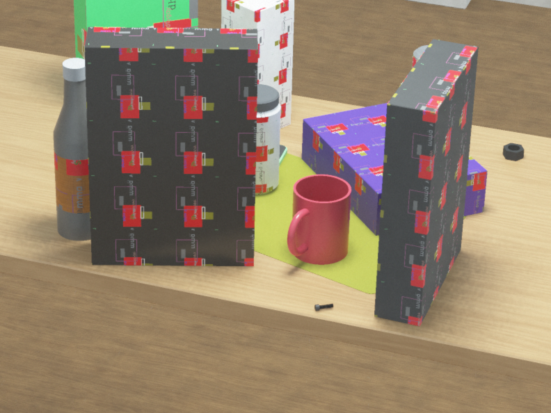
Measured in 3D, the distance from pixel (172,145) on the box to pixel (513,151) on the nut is 56 cm.
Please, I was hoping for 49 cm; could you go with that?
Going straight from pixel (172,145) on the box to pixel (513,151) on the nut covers 56 cm.
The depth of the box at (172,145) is 208 cm.
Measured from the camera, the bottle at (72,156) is 215 cm away.
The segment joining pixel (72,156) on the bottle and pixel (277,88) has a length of 40 cm.
